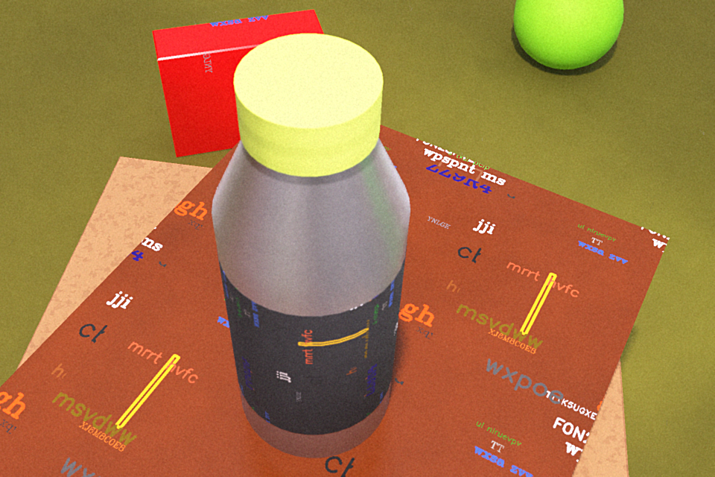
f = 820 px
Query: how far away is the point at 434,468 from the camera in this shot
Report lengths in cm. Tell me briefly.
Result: 24.3cm from the camera.
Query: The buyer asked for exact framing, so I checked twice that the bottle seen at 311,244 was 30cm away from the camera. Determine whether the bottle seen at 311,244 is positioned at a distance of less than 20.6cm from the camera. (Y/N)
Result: N
